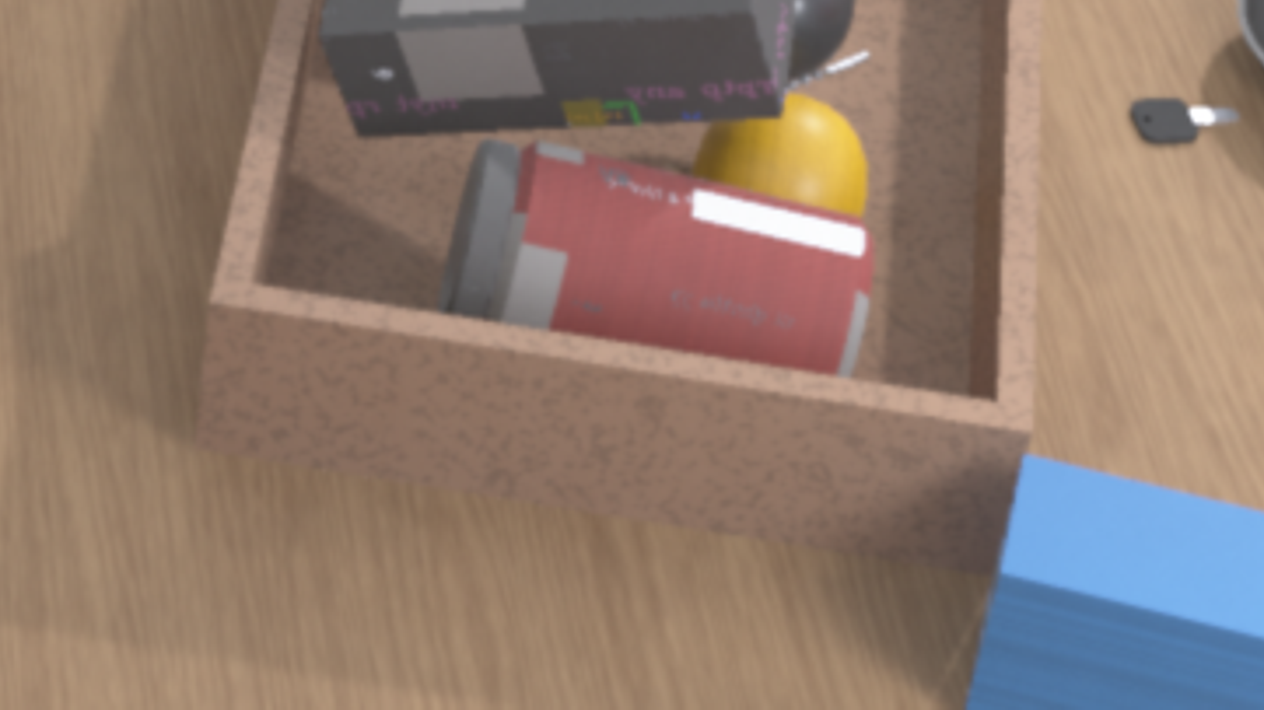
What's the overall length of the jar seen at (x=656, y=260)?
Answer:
Roughly 15 cm
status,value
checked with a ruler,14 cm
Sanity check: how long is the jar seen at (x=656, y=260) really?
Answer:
14 cm
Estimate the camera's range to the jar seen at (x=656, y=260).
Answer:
Roughly 156 cm
